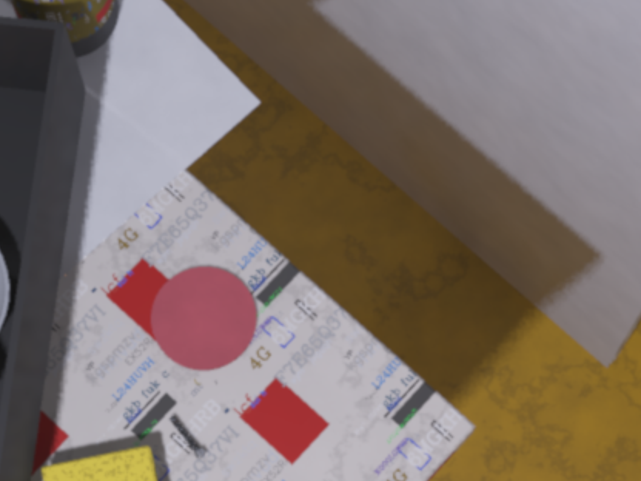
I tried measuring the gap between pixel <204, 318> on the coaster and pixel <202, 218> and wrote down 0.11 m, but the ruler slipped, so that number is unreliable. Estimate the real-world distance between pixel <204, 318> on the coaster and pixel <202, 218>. 0.09 m.
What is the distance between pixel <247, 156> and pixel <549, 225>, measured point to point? 0.51 m.
